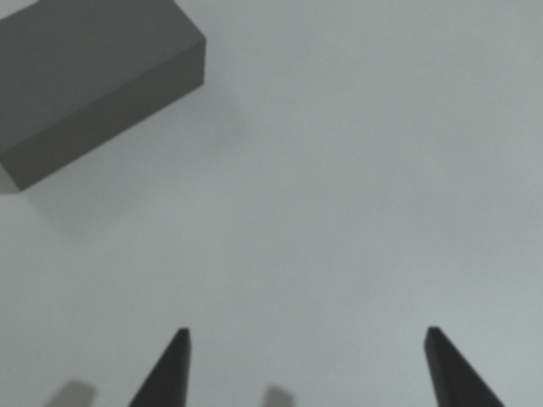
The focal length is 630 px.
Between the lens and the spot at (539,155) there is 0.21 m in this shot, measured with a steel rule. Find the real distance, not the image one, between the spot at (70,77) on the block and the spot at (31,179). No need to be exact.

I get 0.03 m.

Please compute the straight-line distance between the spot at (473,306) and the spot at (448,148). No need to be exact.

Straight line: 0.05 m.

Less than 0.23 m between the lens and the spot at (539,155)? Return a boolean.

true

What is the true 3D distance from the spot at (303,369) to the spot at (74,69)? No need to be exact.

I get 0.1 m.

